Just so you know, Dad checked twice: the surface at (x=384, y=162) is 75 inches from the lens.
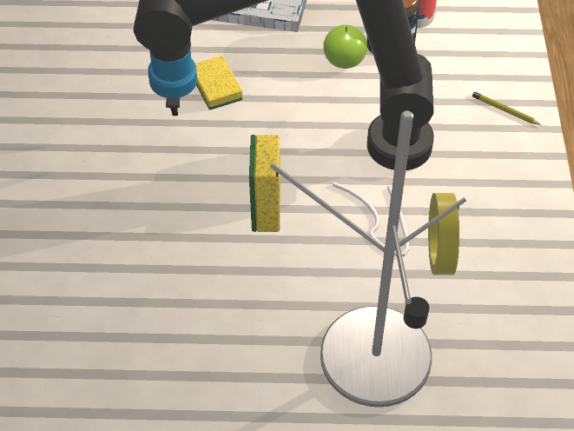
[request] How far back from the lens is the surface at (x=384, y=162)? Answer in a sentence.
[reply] The answer is 75 inches.
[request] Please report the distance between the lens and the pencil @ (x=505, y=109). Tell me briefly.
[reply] Depth: 78.7 inches.
